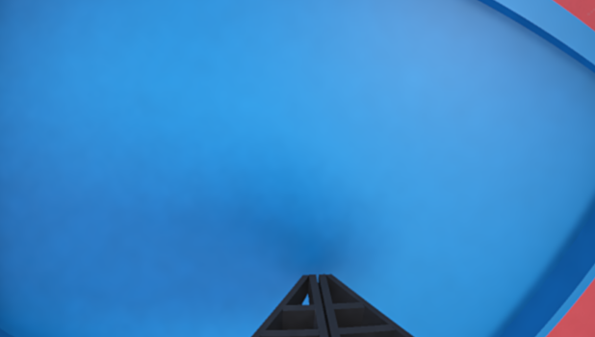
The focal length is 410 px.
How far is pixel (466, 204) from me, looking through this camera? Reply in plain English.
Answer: Maybe 10.2 cm.
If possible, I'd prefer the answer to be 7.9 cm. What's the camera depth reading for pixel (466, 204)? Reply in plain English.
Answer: The camera is 10.2 cm from pixel (466, 204).
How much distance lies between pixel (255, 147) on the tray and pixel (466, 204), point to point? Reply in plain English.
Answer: Roughly 5.7 cm in a straight line.
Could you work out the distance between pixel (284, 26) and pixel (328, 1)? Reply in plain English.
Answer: About 1 cm.
